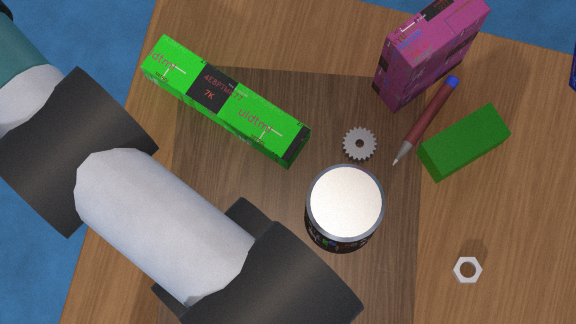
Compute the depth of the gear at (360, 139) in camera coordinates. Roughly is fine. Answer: 44 inches
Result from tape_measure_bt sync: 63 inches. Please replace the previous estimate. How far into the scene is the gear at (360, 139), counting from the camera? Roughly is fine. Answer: 63 inches
